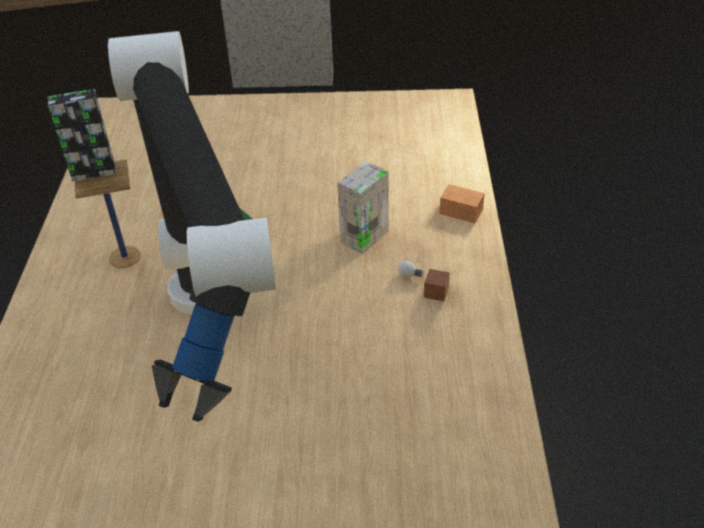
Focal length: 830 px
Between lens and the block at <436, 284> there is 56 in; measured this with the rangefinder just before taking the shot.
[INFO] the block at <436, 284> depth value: 56 in
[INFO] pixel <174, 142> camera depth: 40 in
